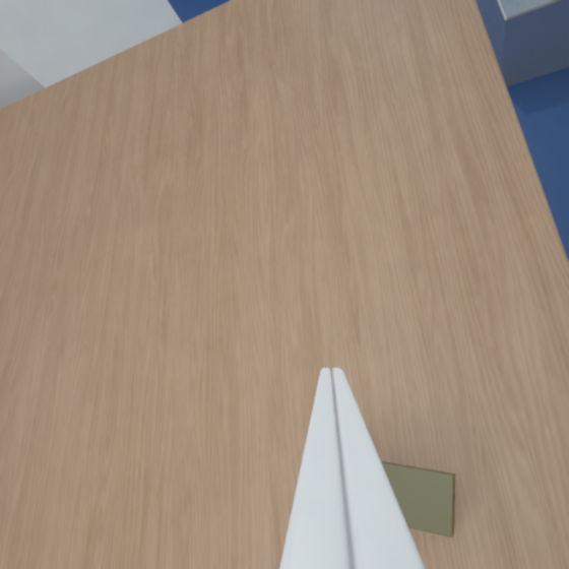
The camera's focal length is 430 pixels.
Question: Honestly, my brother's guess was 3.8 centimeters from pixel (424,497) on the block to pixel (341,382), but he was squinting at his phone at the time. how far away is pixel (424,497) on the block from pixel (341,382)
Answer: approx. 26.3 centimeters

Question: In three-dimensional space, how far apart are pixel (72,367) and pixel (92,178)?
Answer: approx. 29.8 centimeters

